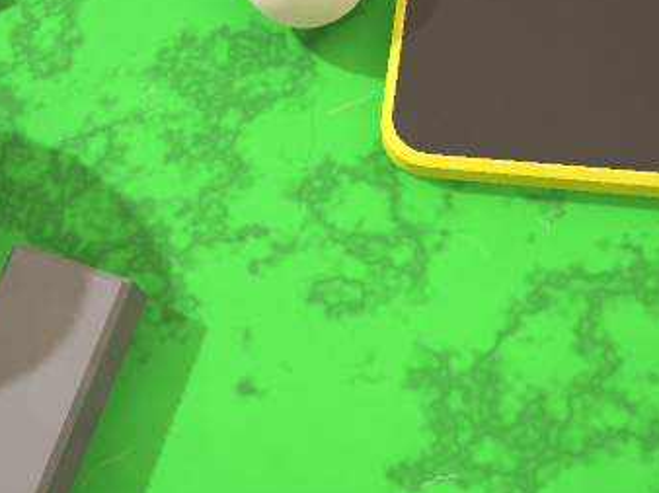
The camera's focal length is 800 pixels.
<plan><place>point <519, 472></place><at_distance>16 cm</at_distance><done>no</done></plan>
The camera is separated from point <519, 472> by 14.7 cm.
